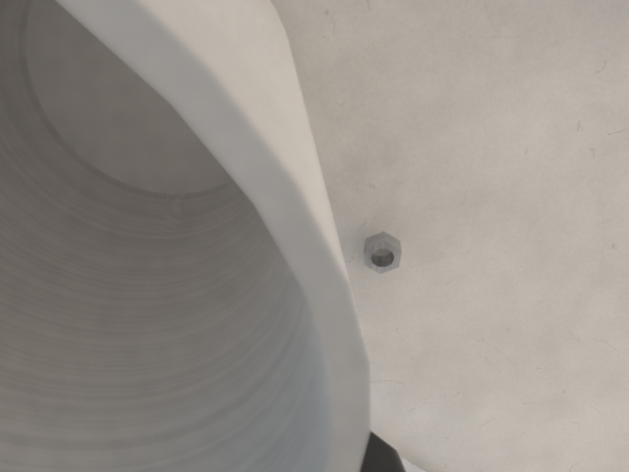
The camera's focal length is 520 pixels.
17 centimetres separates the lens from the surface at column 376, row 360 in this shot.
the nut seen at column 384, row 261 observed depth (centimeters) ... 14.5
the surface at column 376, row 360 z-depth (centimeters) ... 17
